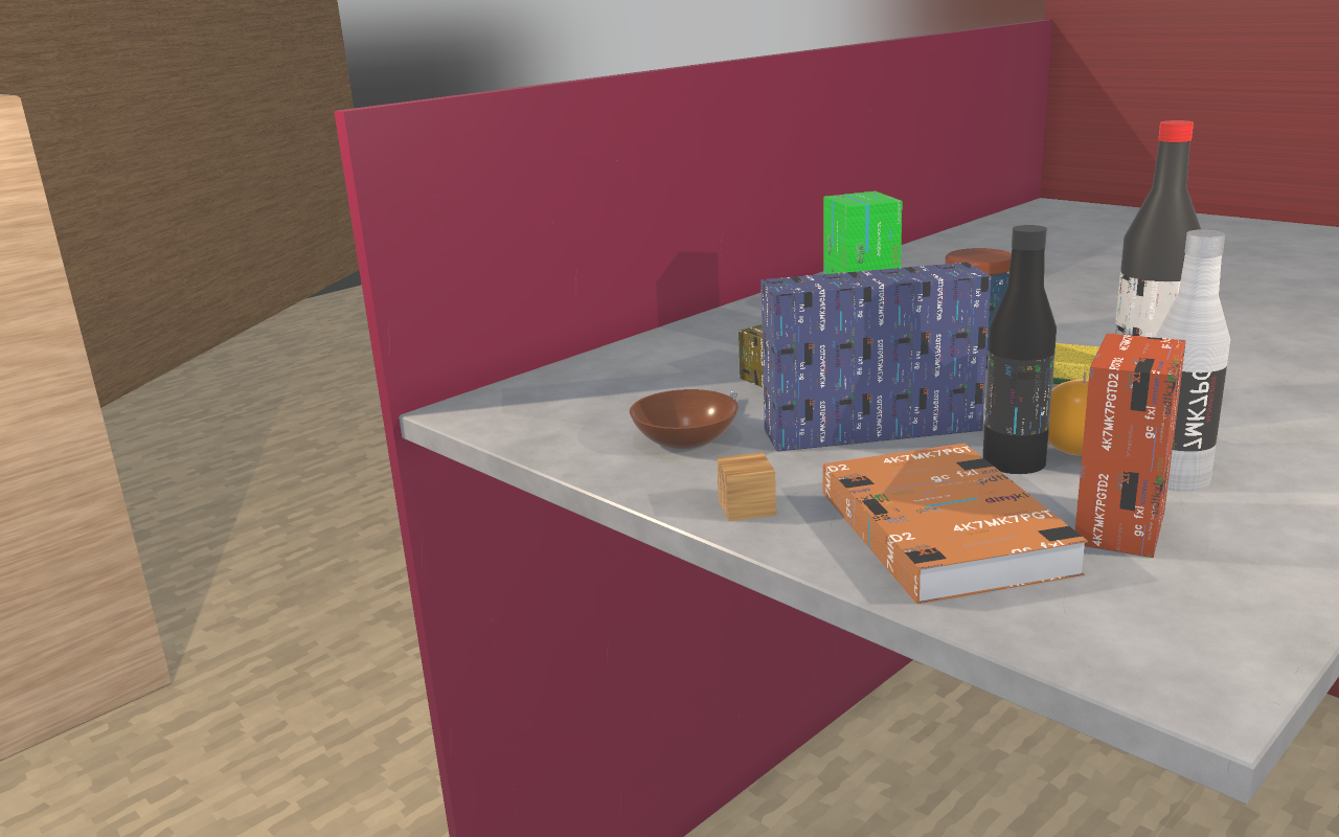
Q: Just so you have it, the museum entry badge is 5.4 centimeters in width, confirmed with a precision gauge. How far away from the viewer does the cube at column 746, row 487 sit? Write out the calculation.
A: Actual size ≈ 5.2 cm
Edge pixels: (717, 490), (775, 483)
Size in pixels = √((775 - 717)² + (490 - 483)²) = 58 px
Focal length ≈ 1110 px
Distance from the camera = focal length × actual size / size in pixels = 1110 × 5.2 / 58 = 99.5 cm
